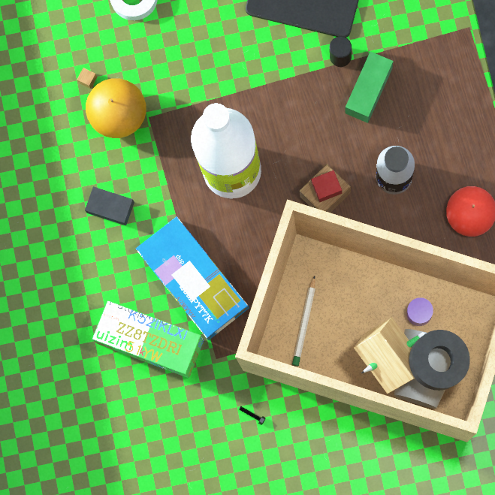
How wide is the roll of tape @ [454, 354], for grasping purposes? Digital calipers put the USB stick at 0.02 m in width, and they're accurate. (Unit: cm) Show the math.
Distance from the camera ≈ 222.7 cm
Endpoints: (418, 339), (460, 380)
Apparent span = √((460 - 418)² + (380 - 339)²) = 59 px
Focal length ≈ 1840 px
Actual span = distance from the camera · apparent span / focal length = 222.7 · 59 / 1840 = 7.1 cm
